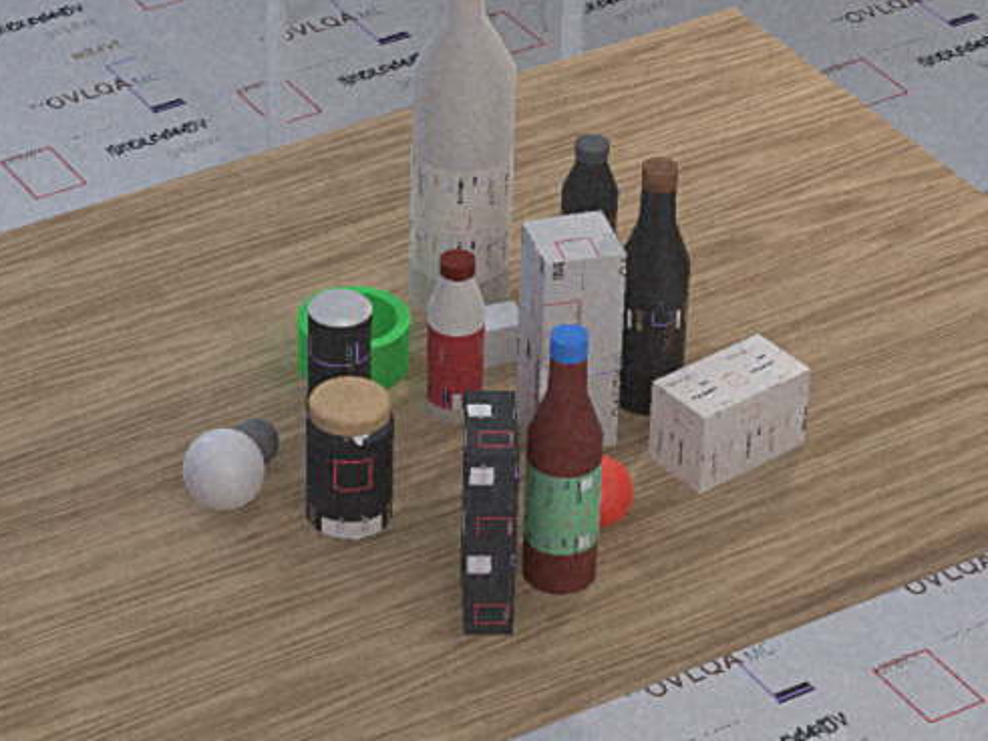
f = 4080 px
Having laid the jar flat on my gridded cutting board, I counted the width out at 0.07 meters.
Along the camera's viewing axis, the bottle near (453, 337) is 3.42 meters out.
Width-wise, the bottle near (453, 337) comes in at 0.05 meters.
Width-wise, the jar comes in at 0.07 meters.
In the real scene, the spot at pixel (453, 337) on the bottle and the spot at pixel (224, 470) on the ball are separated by 0.24 meters, point to point.
